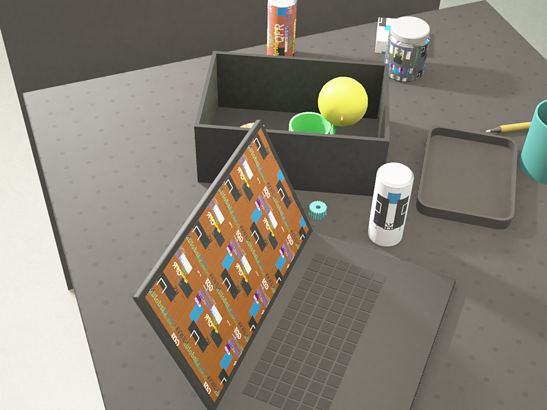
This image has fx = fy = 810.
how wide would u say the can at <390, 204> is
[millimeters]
52 millimetres
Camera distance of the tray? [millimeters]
1352 millimetres
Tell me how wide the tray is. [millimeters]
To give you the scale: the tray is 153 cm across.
I think there's been a mix-up: it looks like 153 millimetres, not 153 cm.
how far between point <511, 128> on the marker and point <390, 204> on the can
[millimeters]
383 millimetres
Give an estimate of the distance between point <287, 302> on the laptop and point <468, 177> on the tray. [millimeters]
408 millimetres
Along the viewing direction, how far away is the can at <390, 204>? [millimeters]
1174 millimetres
